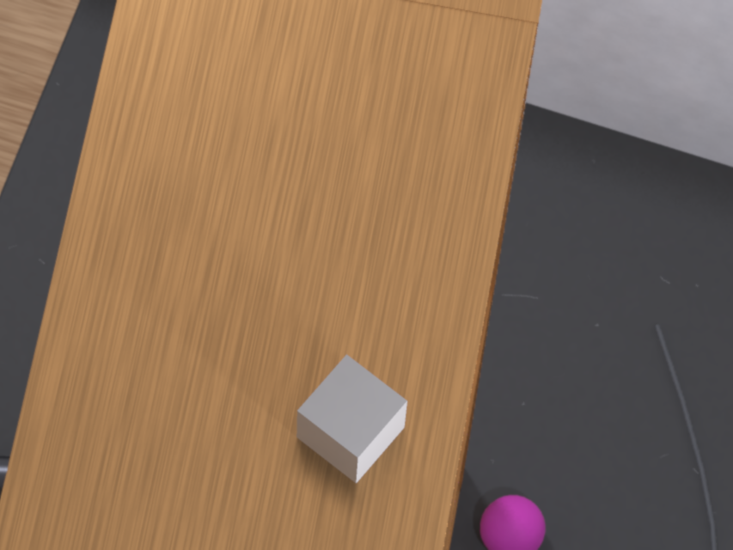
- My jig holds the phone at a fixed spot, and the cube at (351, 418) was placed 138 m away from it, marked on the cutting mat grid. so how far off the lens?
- Roughly 138 centimeters. The 138 m figure must have the wrong number or unit.
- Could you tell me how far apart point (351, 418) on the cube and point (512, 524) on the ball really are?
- 67 centimeters
